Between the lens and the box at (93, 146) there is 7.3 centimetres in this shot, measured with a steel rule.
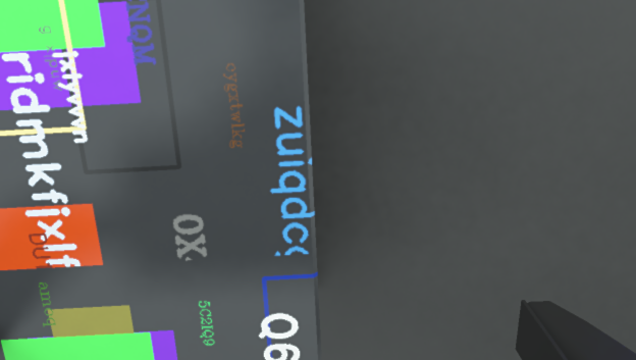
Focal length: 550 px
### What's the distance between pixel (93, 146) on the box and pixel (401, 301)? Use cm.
6.7 centimetres

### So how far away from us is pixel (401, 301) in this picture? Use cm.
11.2 centimetres

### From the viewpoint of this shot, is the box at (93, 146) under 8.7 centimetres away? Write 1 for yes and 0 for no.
1

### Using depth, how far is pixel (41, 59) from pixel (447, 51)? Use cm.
6.4 centimetres

